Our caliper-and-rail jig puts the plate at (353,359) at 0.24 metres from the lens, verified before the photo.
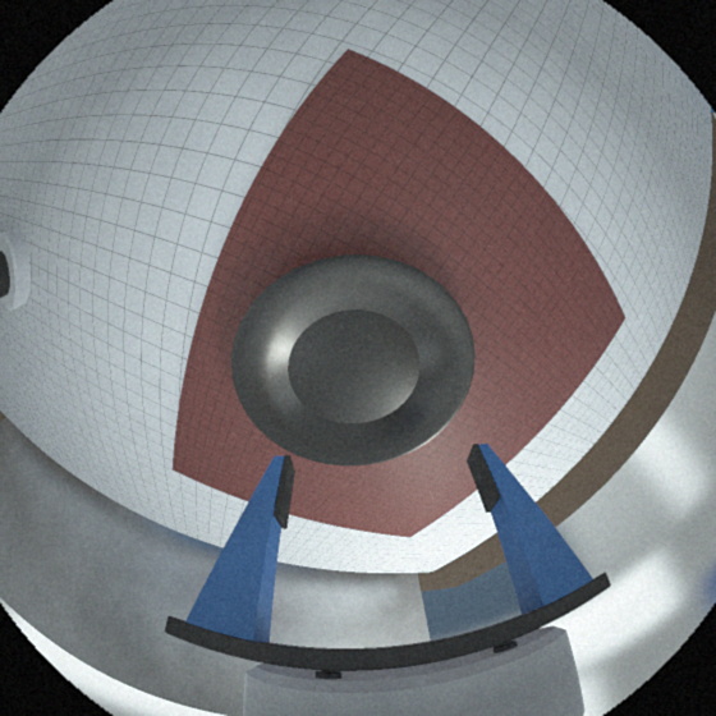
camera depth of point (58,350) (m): 0.211
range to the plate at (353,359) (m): 0.24
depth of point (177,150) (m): 0.142
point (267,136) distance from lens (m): 0.15
